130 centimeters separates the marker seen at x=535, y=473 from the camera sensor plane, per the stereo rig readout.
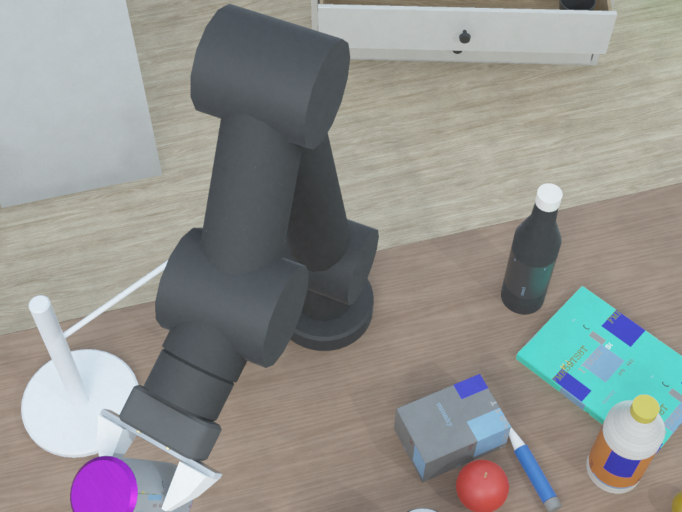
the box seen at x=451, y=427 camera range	129 centimeters
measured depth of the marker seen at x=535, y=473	130 centimeters
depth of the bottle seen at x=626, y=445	120.9 centimeters
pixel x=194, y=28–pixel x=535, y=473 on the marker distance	180.8 centimeters
